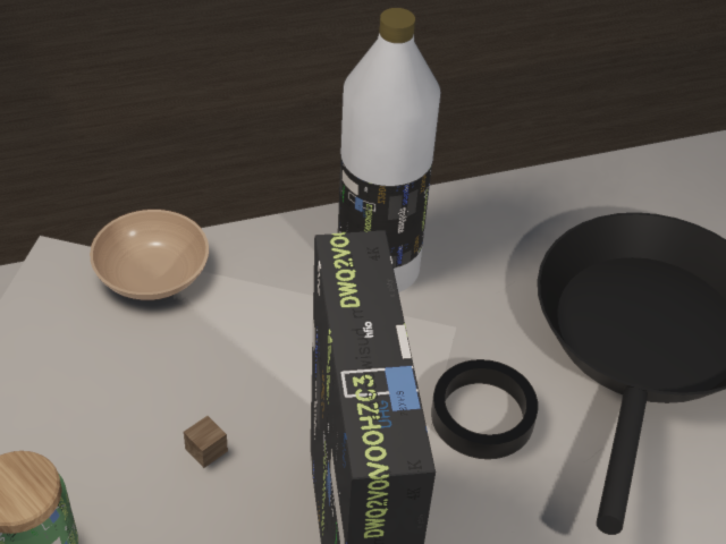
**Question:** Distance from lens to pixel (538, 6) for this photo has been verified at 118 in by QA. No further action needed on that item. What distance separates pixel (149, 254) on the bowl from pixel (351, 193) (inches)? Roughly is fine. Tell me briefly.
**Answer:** It comes to 10 in.

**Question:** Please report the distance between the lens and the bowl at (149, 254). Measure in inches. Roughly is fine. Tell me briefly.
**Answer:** That's 49 in.

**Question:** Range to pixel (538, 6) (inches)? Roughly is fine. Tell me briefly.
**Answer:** Depth: 118 in.

